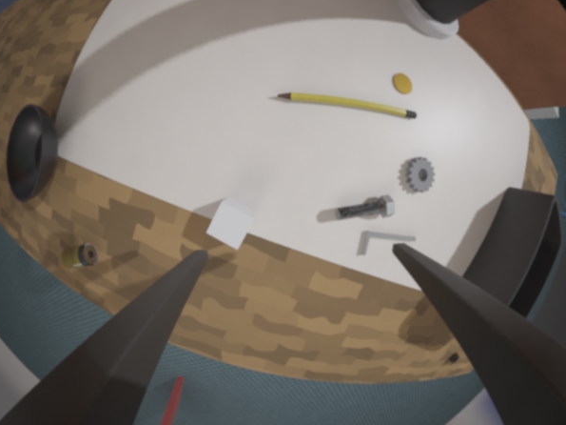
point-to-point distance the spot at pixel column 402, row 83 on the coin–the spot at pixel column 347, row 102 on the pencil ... 7.5cm
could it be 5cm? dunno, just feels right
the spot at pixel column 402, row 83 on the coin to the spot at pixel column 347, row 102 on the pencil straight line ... 7.5cm
